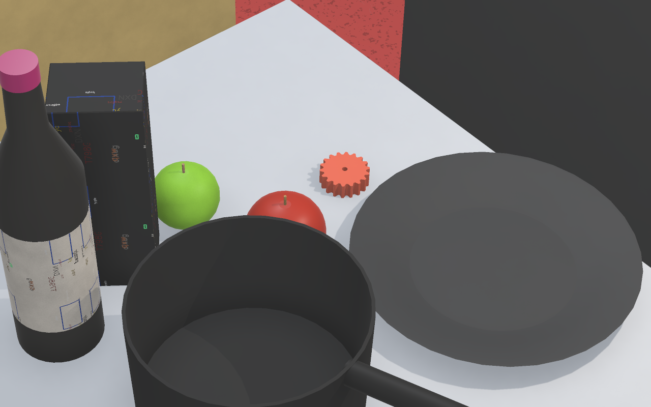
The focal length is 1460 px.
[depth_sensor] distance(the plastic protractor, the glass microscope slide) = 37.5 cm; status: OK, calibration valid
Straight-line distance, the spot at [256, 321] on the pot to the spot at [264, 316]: 0.9 cm.
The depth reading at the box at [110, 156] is 120.6 cm.
